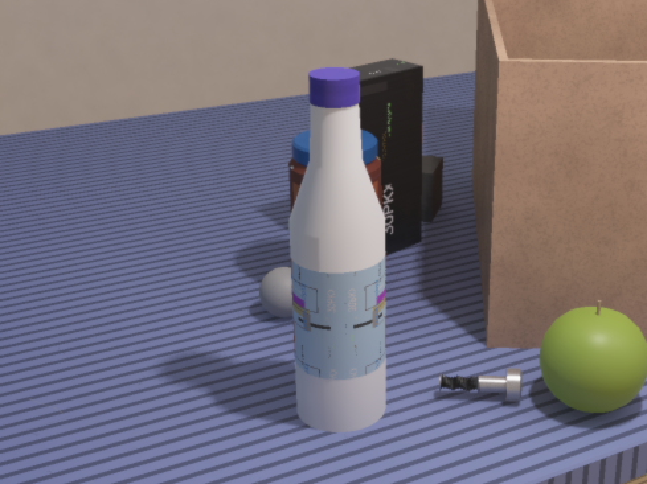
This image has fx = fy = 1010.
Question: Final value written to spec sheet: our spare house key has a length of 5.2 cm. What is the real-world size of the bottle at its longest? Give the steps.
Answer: Distance from the camera ≈ 62.5 cm
Edges: (336, 68), (336, 431)
Apparent span = 431 - 68 = 363 px
Physical span = distance from the camera × apparent span / focal length = 62.5 × 363 / 1010 = 22.5 cm
